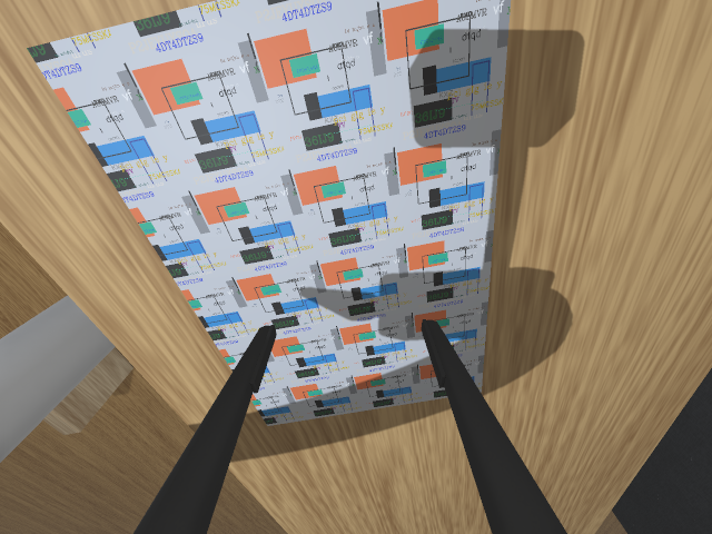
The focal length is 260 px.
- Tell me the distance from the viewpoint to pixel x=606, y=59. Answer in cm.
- 12.6 centimeters
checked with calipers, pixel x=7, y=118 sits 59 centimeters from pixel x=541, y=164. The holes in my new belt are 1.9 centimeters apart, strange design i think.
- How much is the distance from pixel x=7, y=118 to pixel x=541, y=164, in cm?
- 59 centimeters
